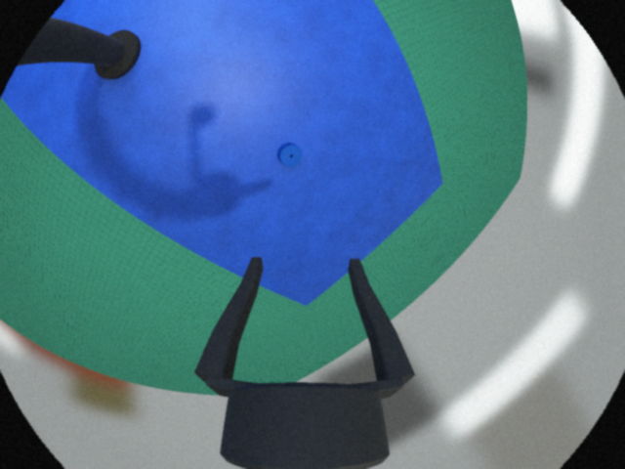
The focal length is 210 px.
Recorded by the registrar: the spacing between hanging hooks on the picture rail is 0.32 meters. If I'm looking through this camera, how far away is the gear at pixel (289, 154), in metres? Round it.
0.39 meters.
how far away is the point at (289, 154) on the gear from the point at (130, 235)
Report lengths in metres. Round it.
1.42 meters
